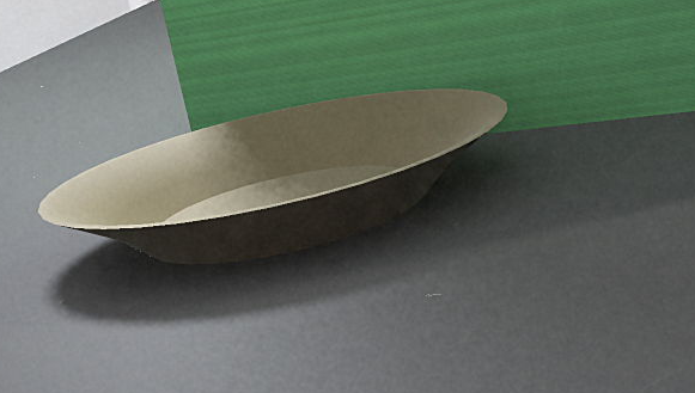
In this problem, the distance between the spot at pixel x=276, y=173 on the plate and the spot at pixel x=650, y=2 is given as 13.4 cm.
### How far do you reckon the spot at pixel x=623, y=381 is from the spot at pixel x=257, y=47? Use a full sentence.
Measured in 3D, the distance from the spot at pixel x=623, y=381 to the spot at pixel x=257, y=47 is 30.4 cm.

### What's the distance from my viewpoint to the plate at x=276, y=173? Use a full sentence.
The depth of the plate at x=276, y=173 is 56.8 cm.

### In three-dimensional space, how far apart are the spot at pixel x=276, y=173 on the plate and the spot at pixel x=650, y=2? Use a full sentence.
The straight-line distance between the spot at pixel x=276, y=173 on the plate and the spot at pixel x=650, y=2 is 13.4 cm.

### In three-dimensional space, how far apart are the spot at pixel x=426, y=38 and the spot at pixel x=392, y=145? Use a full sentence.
Measured point to point, the spot at pixel x=426, y=38 and the spot at pixel x=392, y=145 are 4.7 cm apart.

